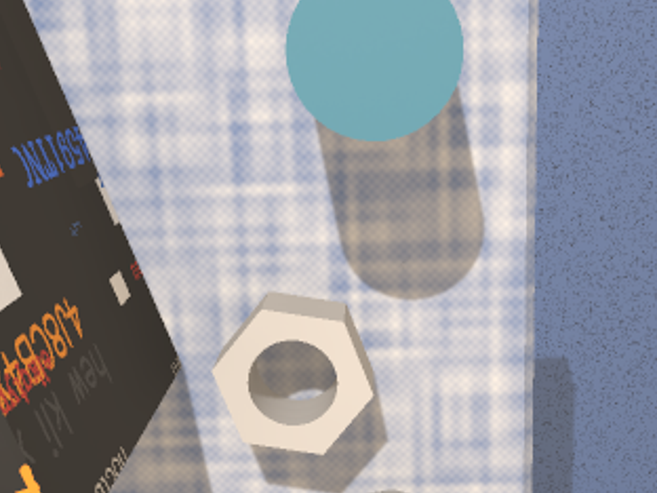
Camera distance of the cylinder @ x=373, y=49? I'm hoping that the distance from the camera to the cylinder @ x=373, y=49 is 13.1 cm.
About 15.7 cm
